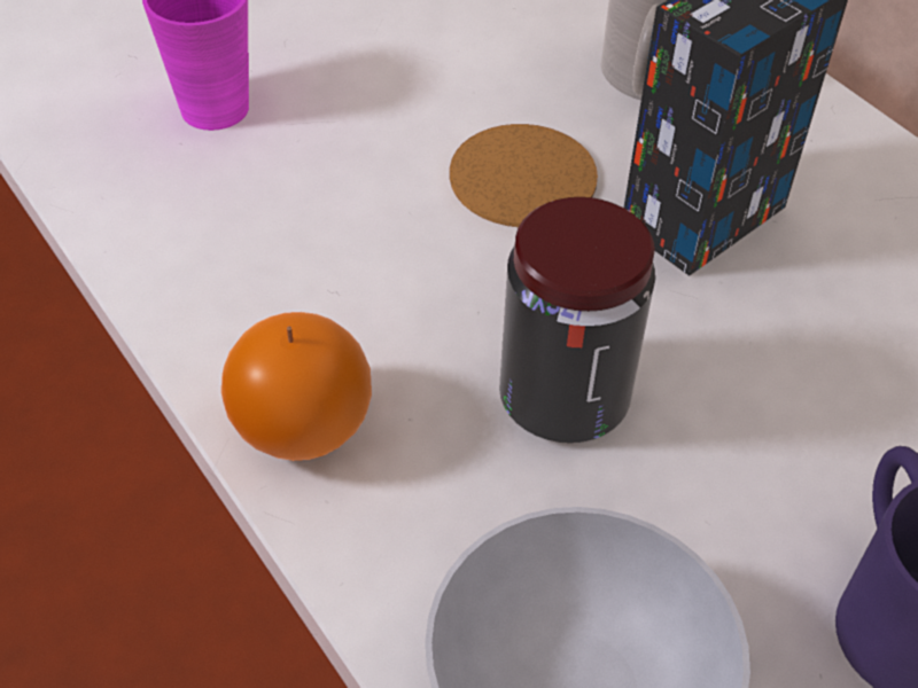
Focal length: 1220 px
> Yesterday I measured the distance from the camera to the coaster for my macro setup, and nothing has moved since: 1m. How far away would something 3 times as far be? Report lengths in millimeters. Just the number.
3000
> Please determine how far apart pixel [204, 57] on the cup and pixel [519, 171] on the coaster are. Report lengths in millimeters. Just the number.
268
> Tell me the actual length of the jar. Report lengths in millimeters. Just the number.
166
